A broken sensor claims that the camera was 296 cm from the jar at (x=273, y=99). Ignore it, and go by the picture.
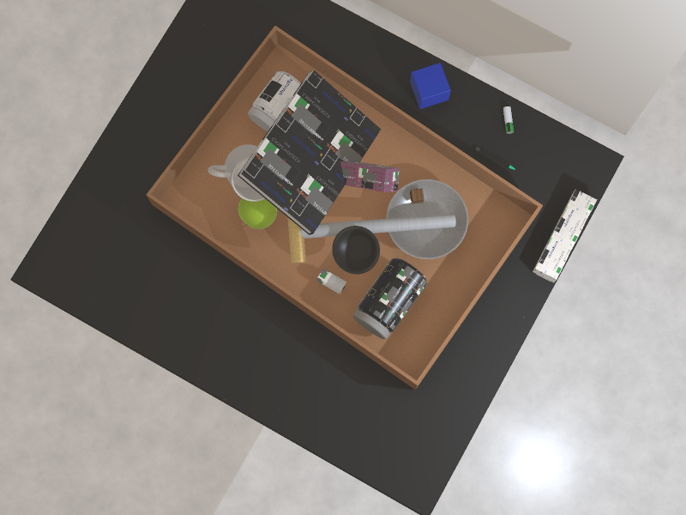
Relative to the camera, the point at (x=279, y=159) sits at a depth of 228 cm.
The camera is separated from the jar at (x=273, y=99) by 239 cm.
